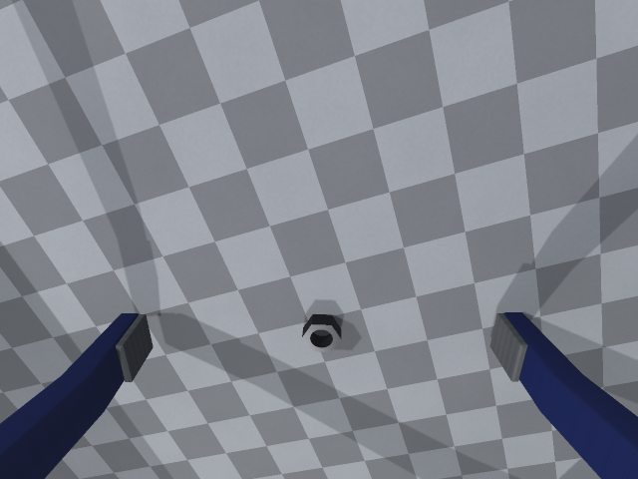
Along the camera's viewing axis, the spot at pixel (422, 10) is 0.077 m out.
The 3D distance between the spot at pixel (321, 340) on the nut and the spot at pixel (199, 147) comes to 0.063 m.
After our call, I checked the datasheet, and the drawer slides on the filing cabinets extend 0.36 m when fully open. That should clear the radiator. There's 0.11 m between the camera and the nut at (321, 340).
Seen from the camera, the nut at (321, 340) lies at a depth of 0.11 m.
